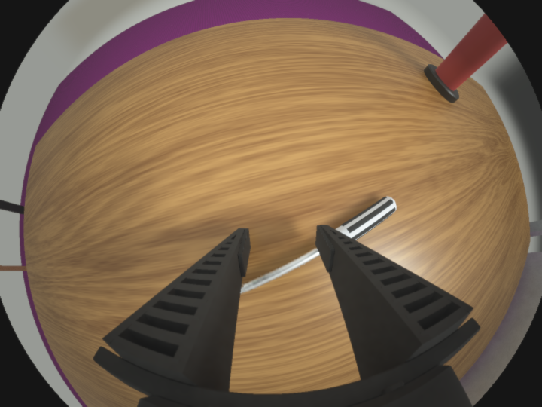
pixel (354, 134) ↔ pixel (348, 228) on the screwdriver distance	9 centimeters
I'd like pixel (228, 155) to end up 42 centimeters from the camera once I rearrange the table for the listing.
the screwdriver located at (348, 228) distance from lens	11.3 centimeters
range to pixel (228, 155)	13.6 centimeters
